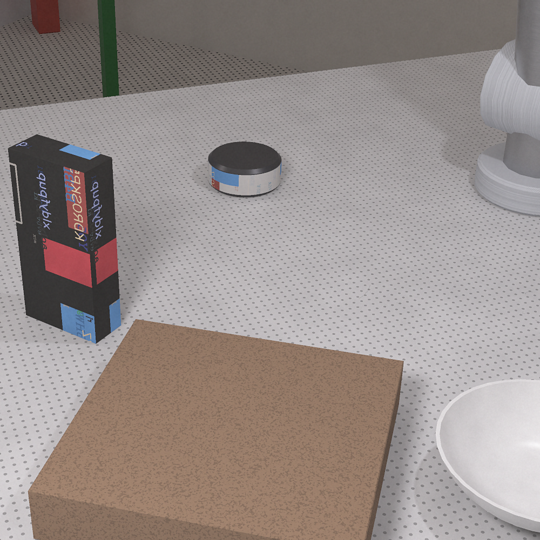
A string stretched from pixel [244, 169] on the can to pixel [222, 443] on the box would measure 48 centimeters.
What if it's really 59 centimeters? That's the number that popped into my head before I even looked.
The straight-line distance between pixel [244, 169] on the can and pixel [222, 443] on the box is 48 centimeters.
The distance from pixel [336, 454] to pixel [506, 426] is 16 centimeters.
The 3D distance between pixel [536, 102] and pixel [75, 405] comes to 59 centimeters.
